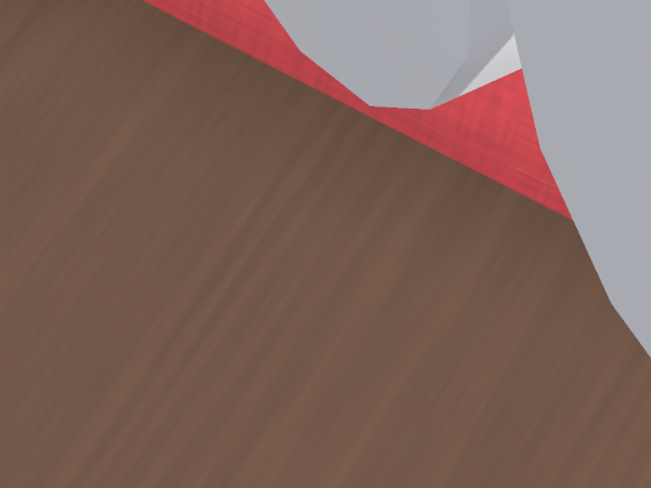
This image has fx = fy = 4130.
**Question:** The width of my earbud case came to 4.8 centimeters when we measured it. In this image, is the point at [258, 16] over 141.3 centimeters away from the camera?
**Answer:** no

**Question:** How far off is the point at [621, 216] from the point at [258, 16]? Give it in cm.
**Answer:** 56.7 centimeters

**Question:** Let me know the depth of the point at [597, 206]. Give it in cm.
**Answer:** 52.8 centimeters

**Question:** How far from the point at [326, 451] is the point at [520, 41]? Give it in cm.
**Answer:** 51.5 centimeters

